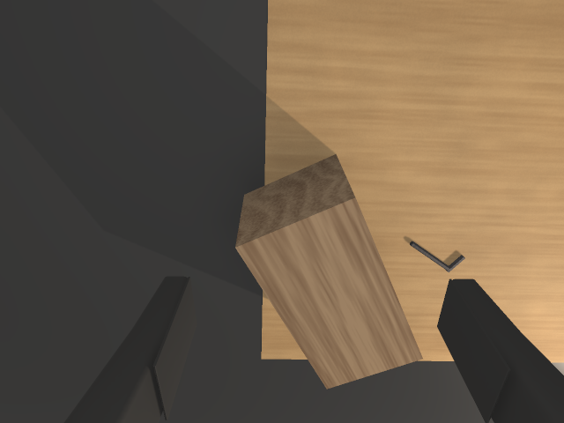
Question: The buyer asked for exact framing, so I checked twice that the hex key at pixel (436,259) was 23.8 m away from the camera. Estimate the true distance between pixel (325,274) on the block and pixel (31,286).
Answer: 20.6 centimeters.

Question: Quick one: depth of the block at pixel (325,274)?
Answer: 17.5 centimeters.

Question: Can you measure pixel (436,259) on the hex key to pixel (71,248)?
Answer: 23.7 centimeters.

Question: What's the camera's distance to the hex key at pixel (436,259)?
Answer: I think there's been a mix-up: it looks like 23.8 centimeters, not 23.8 m.

